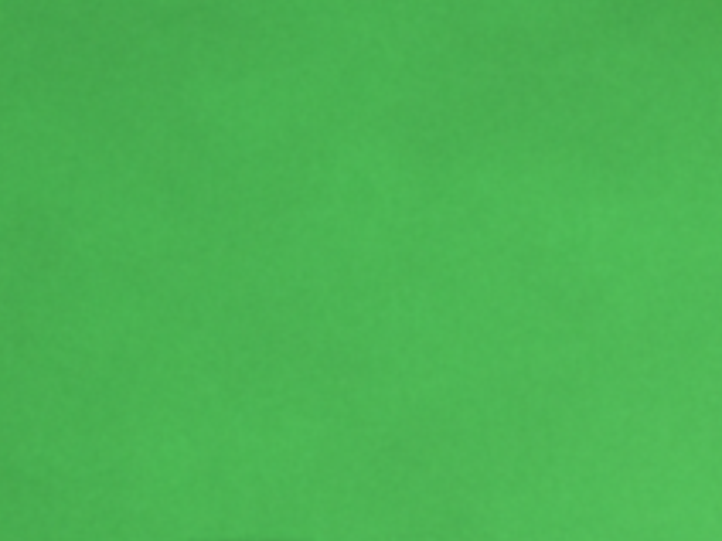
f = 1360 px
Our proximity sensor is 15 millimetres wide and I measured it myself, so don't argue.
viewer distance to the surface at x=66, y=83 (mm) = 260
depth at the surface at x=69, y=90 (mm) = 259
